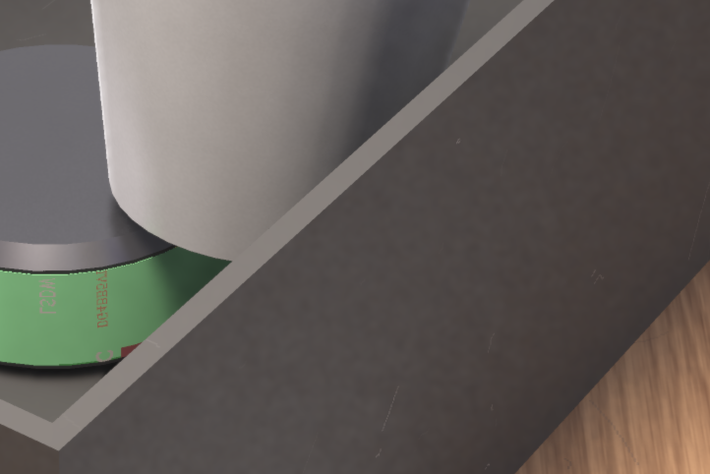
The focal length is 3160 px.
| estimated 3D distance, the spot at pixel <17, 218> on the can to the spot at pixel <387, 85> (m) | 0.09 |
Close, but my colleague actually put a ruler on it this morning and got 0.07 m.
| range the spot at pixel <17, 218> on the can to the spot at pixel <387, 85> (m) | 0.07 |
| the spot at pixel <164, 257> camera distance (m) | 0.51 |
